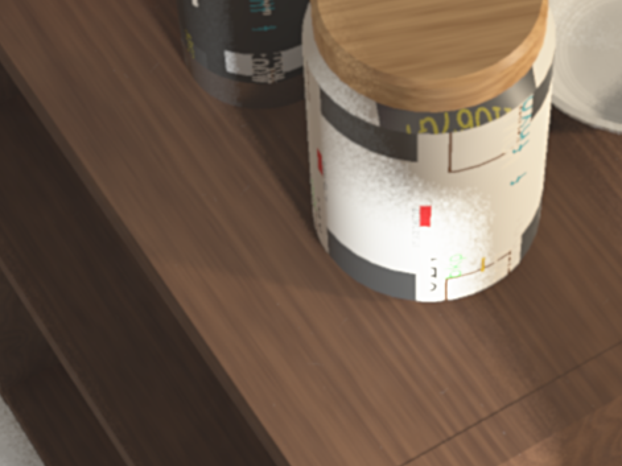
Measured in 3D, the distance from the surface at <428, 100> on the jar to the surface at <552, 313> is 12 cm.
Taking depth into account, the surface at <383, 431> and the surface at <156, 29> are 19.1 cm apart.
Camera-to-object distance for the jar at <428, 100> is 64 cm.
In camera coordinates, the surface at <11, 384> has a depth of 130.6 cm.
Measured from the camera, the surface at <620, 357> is 71.6 cm away.
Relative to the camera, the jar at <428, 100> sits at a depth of 64 cm.
